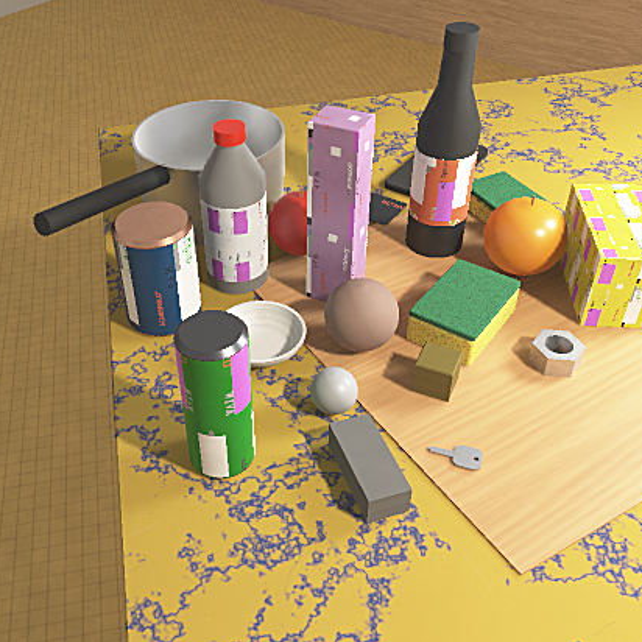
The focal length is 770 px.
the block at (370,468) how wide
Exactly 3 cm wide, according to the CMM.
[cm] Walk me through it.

True span ≈ 3.0 cm (your figure)
No estimate is needed, so the answer is 3.0 cm.
